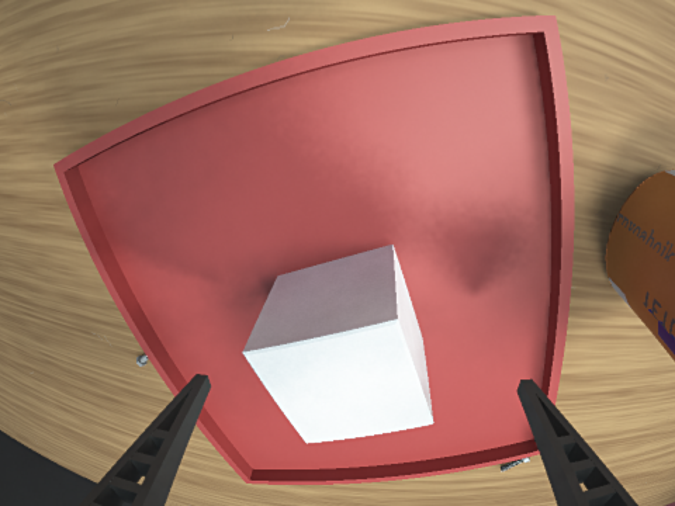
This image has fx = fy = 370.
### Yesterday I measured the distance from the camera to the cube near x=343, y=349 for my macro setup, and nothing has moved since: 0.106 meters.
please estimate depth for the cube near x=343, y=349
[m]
0.106m

